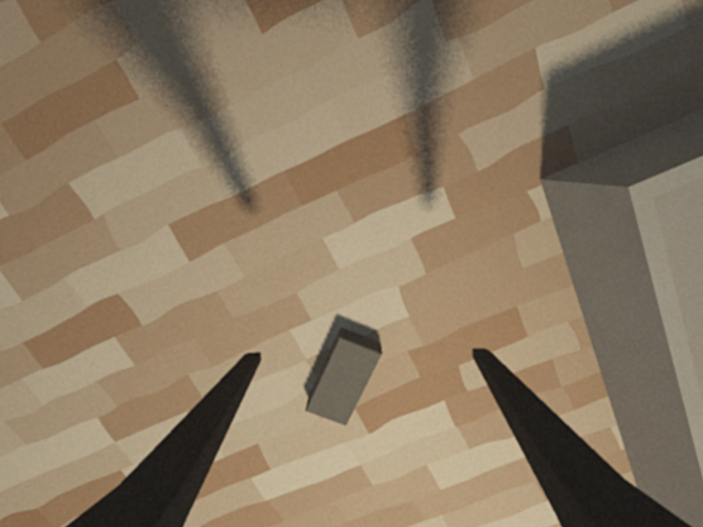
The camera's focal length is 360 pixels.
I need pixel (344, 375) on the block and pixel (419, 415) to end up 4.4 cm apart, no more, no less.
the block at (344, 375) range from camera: 19.5 cm.
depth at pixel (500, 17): 15.8 cm.
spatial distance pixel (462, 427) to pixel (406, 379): 4.8 cm.
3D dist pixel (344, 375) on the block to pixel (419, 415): 5.8 cm.
